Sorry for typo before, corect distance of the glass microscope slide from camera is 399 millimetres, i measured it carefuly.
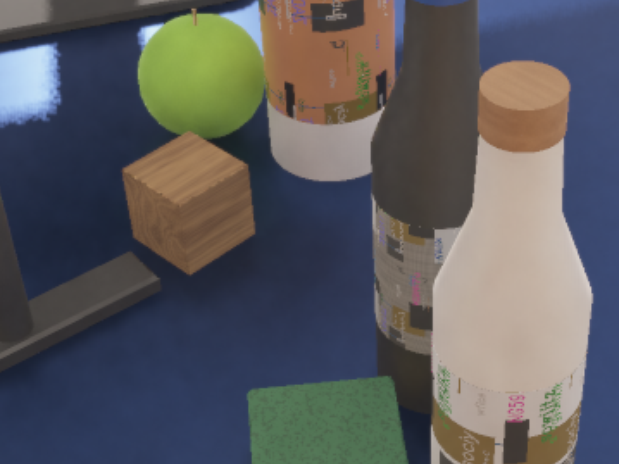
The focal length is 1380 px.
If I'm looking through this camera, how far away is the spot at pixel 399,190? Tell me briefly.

Close to 583 millimetres.

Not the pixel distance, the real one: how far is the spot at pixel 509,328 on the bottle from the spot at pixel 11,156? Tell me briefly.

approx 442 millimetres

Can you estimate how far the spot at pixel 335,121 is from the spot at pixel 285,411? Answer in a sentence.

That's roughly 216 millimetres.

